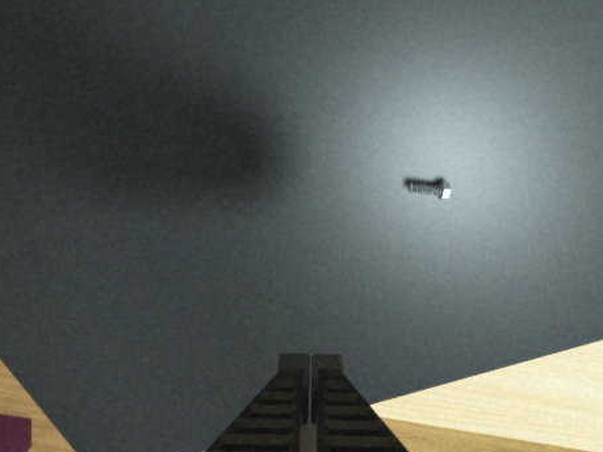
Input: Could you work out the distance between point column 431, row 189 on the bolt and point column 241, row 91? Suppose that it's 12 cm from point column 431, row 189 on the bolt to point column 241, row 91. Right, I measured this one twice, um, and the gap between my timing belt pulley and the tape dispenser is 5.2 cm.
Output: 12 cm
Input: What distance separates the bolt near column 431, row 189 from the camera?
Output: 23.6 cm
